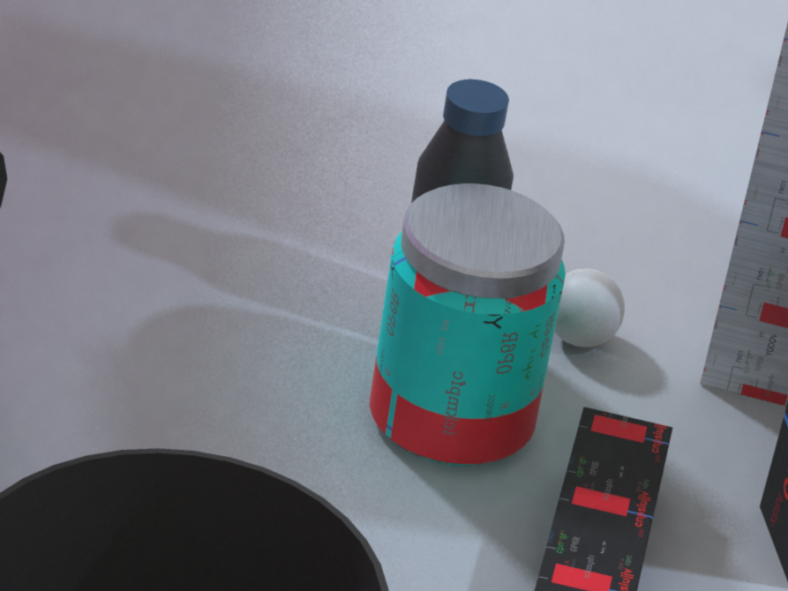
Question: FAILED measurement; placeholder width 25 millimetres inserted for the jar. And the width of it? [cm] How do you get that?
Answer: Distance from the camera ≈ 123.1 cm
Endpoints: (383, 308), (552, 341)
Apparent size = √((552 − 383)² + (341 − 308)²) = 172 px
Focal length ≈ 2650 px
Actual size = distance from the camera × apparent size ÷ focal length = 123.1 × 172 ÷ 2650 = 8.0 cm
